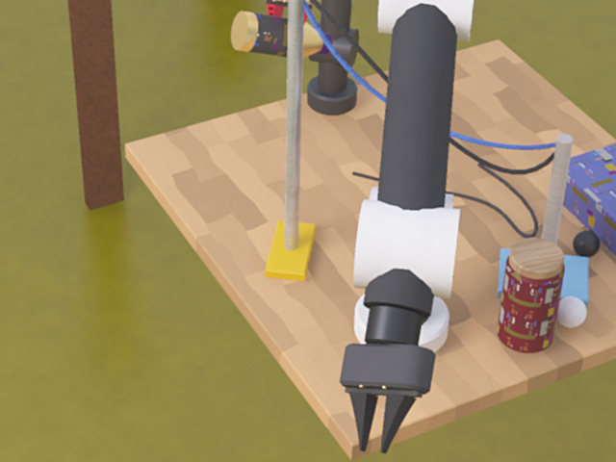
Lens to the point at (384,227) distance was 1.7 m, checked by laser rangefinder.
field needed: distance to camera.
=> 1.7 m
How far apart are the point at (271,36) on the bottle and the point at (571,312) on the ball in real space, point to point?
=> 0.57 m
